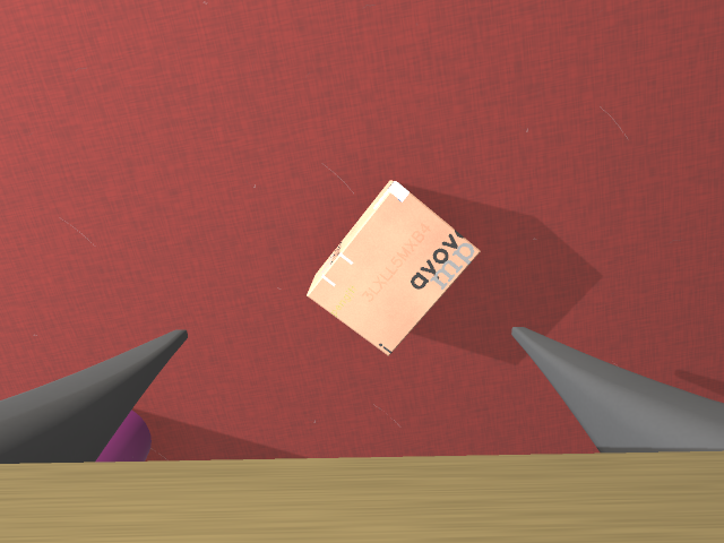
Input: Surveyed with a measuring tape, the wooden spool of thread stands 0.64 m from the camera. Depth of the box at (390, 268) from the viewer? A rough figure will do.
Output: 0.21 m
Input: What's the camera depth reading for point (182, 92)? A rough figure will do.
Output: 0.23 m
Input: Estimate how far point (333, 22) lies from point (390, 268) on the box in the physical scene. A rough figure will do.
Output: 0.14 m
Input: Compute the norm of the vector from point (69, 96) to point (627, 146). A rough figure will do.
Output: 0.33 m
